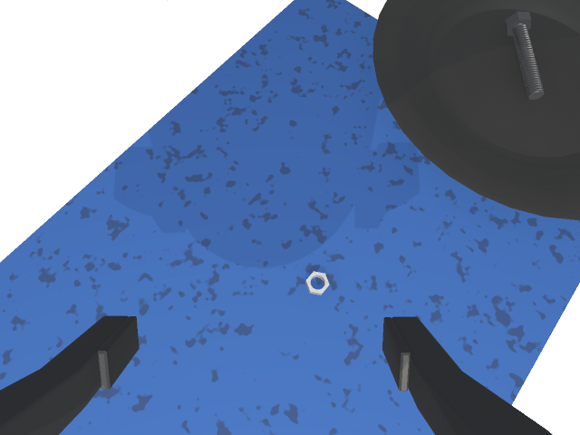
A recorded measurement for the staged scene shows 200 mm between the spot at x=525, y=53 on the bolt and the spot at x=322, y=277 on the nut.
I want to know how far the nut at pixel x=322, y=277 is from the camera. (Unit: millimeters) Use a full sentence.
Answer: The camera sees the nut at pixel x=322, y=277 at a depth of 215 mm.
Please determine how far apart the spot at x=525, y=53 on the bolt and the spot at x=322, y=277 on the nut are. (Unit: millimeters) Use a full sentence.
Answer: Measured point to point, the spot at x=525, y=53 on the bolt and the spot at x=322, y=277 on the nut are 200 mm apart.
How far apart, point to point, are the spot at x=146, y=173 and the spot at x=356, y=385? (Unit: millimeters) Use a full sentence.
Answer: In the real scene, the spot at x=146, y=173 and the spot at x=356, y=385 are separated by 167 mm, point to point.
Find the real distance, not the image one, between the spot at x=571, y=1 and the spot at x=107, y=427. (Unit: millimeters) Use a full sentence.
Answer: From the spot at x=571, y=1 to the spot at x=107, y=427 it is 393 mm.
